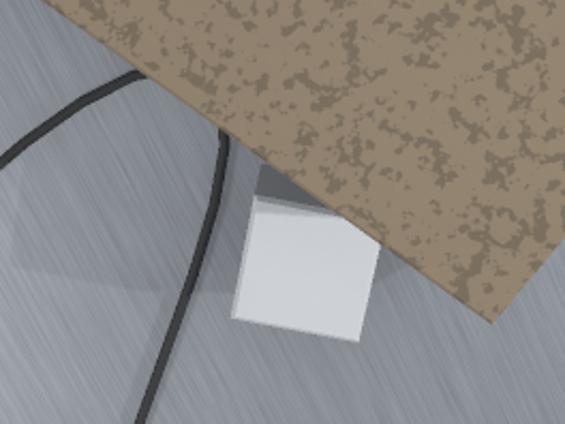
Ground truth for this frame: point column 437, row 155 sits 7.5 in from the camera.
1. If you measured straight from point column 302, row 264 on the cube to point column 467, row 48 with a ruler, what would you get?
Approx. 3.7 in
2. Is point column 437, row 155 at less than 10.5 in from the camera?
Yes
